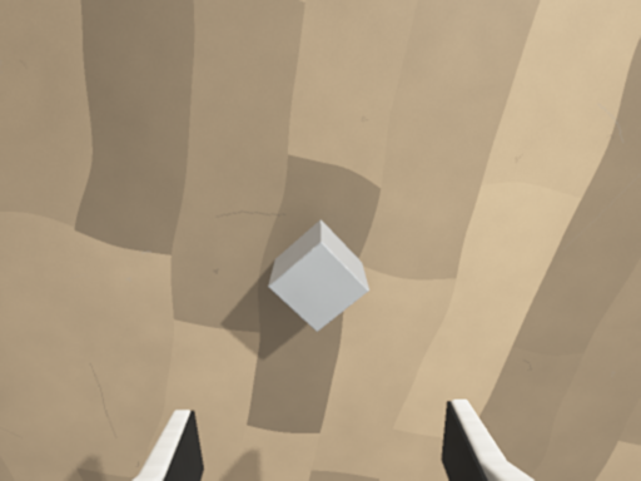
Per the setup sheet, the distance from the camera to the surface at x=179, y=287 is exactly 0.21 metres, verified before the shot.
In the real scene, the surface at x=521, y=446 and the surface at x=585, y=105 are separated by 0.21 metres, point to point.
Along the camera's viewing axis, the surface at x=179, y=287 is 0.21 metres out.
